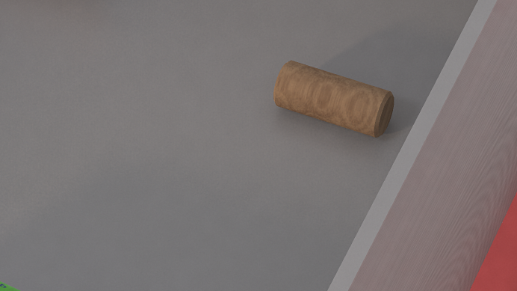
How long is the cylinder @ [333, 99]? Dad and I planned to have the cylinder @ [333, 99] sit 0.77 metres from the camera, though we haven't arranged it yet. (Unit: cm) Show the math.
Distance ~ 126.3 cm
Edges: (276, 80), (390, 116)
Apparent size = sqrt((390 - 276)**2 + (116 - 80)**2) = 120 px
Focal length ~ 2760 px
Physical size = distance * apparent size / focal length = 126.3 * 120 / 2760 = 5.5 cm
